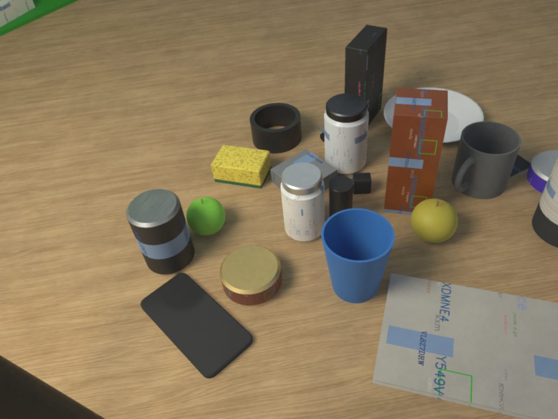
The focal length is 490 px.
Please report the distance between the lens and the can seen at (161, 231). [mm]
Approximately 655 mm.
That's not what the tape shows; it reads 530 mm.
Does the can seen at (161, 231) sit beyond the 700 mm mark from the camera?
nope
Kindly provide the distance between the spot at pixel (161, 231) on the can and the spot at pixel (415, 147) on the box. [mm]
Straight line: 294 mm.
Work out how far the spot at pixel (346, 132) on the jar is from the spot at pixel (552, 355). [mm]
336 mm
